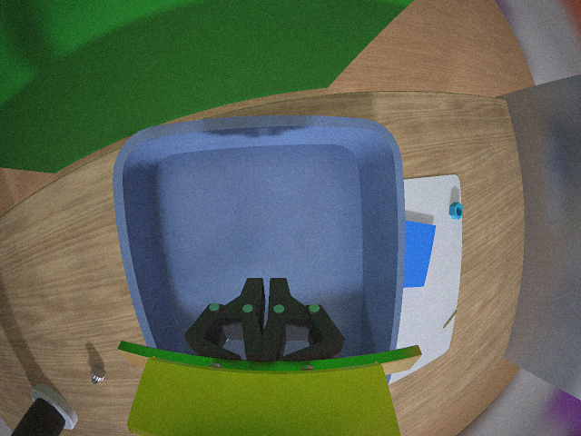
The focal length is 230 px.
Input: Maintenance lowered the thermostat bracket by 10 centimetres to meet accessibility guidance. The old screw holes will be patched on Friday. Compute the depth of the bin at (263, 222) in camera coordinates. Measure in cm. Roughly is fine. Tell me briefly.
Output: 20 centimetres or so.
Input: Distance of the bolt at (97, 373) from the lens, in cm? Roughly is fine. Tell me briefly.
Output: Approximately 16 centimetres.
